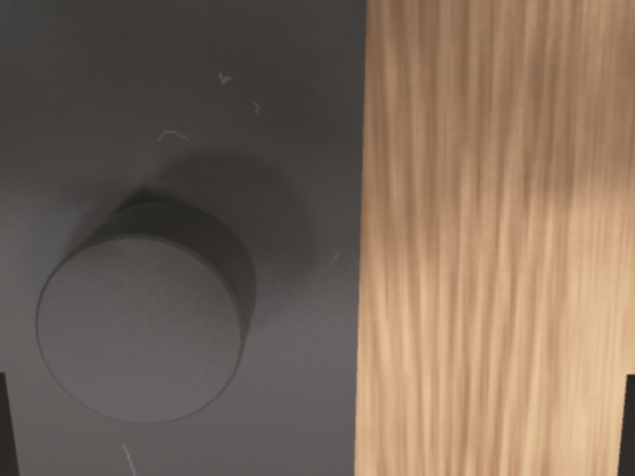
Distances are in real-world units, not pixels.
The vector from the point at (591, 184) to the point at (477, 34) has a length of 0.063 m.
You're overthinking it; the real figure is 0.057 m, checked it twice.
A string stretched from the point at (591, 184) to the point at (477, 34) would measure 0.057 m.
